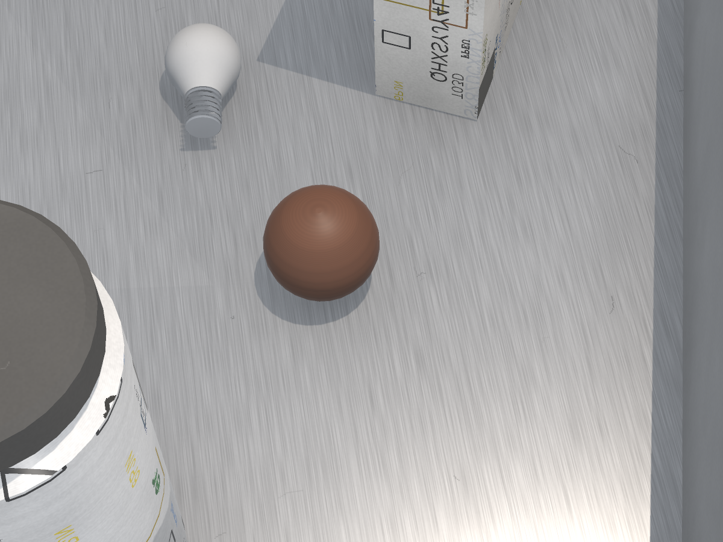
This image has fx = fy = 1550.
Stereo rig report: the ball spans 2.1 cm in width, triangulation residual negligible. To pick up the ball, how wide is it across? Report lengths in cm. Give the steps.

Physical size = 2.1 cm (from the question)
There's nothing to calculate: the width is 2.1 cm.
